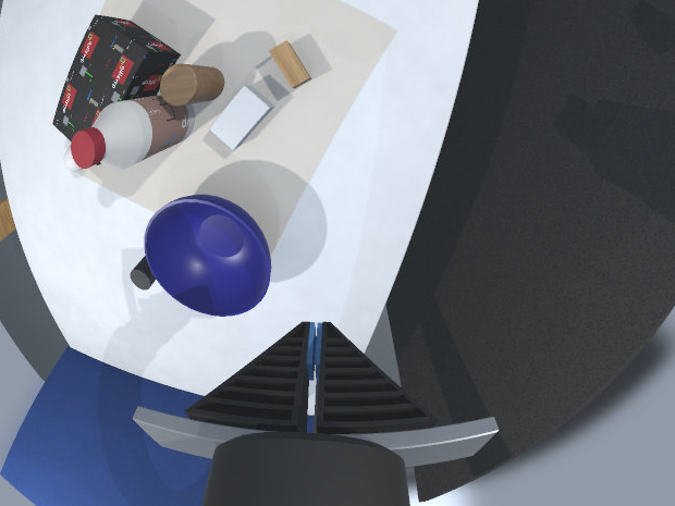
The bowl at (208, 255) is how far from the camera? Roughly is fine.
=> 36 cm
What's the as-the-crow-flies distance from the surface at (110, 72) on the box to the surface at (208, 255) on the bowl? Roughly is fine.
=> 26 cm
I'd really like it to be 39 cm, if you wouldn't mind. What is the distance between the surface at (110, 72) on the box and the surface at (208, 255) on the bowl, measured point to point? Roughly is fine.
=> 26 cm
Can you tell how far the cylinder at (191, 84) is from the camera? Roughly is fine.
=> 19 cm
